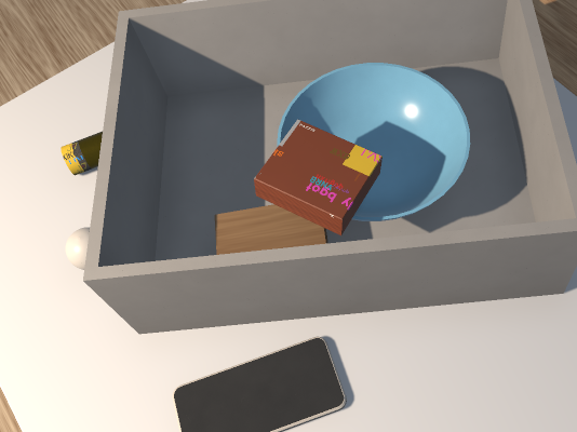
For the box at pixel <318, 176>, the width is 3.5 inches.
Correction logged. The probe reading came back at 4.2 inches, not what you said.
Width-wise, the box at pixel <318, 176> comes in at 4.2 inches.
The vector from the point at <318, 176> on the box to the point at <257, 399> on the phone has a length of 9.5 inches.
